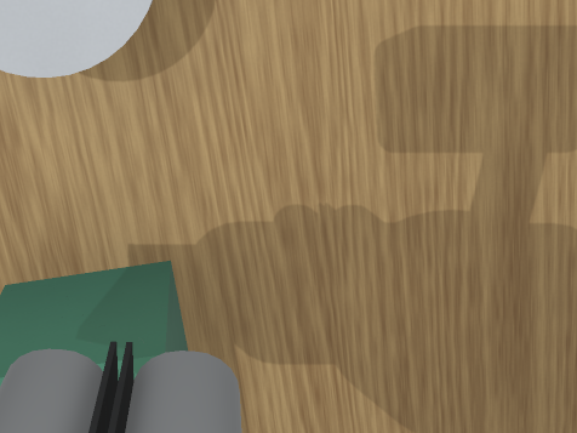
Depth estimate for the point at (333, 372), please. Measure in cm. 23.7 centimetres
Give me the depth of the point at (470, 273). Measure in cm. 22.9 centimetres
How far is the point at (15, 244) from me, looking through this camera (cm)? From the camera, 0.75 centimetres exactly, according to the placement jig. It looks closer to 20.8 centimetres, so I'd double-check that 0.75 centimetres.
